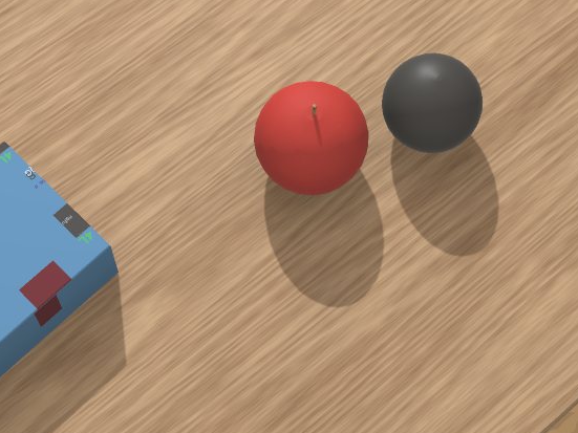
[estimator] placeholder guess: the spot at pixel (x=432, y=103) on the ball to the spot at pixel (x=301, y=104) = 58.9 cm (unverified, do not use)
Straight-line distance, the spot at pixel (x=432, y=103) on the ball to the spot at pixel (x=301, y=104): 8.4 cm.
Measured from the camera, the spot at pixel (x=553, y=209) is 79.3 cm away.
